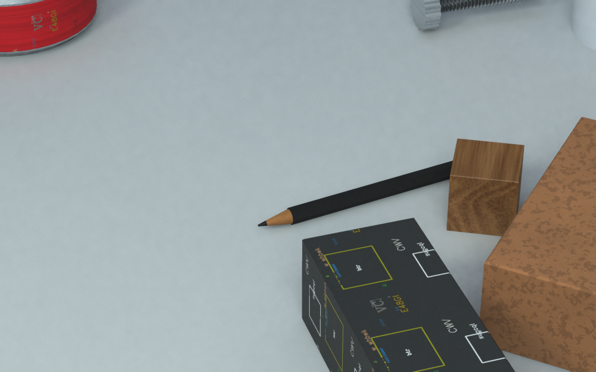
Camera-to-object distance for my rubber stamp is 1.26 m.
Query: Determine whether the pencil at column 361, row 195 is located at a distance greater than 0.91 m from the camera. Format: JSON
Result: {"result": false}
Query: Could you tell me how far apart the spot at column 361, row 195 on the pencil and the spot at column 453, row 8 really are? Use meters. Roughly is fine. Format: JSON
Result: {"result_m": 0.16}
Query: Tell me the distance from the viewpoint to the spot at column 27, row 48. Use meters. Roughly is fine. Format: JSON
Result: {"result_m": 0.84}
